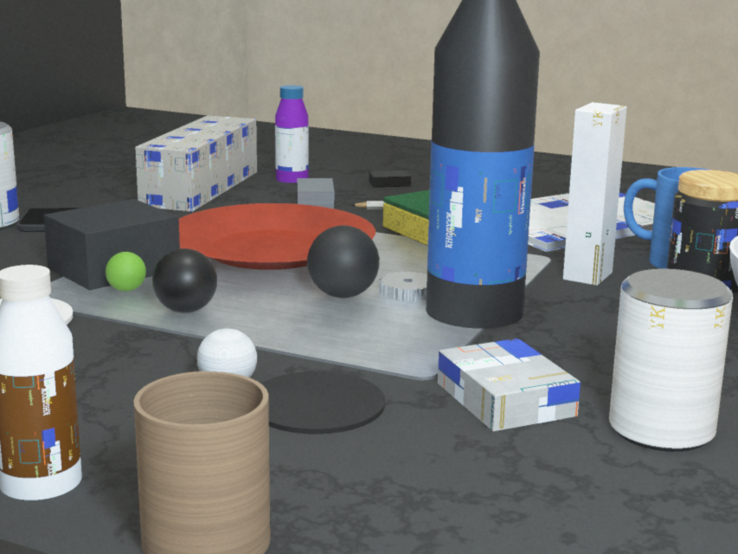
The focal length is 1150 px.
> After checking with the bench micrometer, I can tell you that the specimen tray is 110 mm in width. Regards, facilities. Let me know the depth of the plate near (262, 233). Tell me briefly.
The range from the camera to the plate near (262, 233) is 1248 mm.
